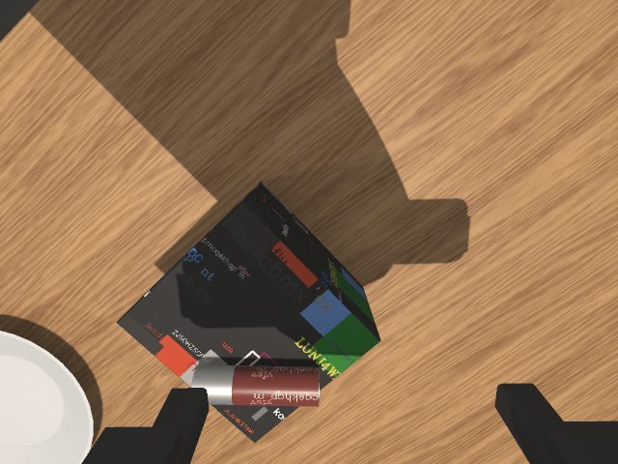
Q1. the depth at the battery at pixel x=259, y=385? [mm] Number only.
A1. 218

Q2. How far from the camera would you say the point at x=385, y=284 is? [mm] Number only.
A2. 315

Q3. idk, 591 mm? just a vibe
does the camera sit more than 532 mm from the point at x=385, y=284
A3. no

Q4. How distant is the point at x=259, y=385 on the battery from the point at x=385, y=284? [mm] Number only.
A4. 138

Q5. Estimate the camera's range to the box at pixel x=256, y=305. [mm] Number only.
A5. 227

